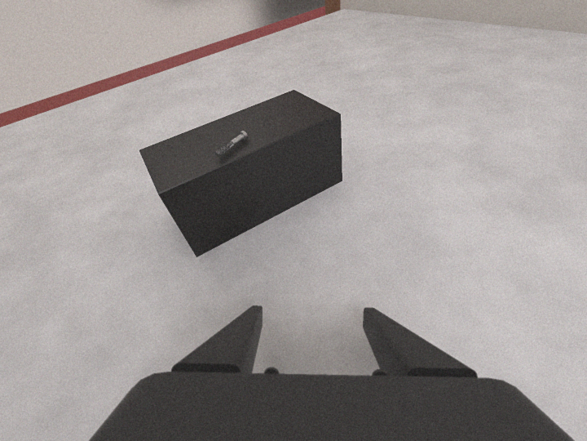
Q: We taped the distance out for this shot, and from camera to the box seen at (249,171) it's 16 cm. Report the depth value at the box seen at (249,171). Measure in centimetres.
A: 16
